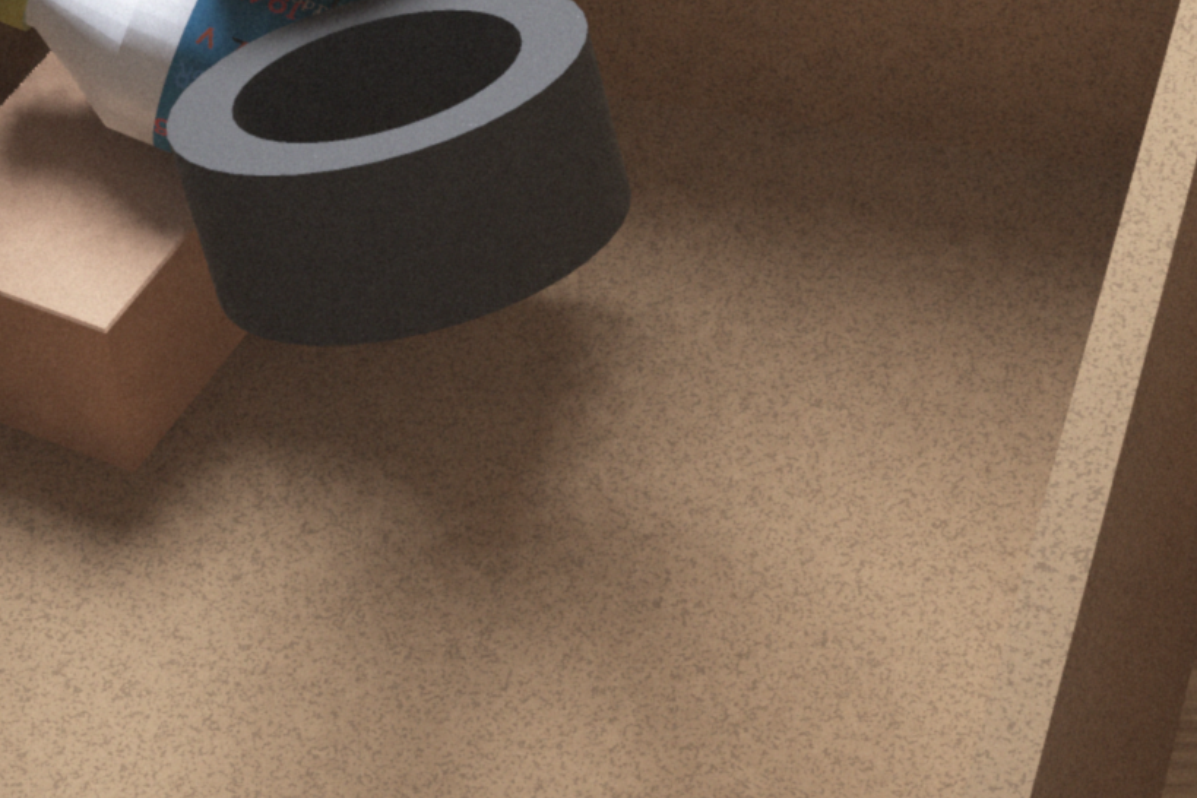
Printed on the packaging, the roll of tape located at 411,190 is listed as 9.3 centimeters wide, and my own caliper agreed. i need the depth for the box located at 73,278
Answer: Approx. 104.8 centimeters
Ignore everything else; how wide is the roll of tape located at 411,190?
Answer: 9.3 centimeters
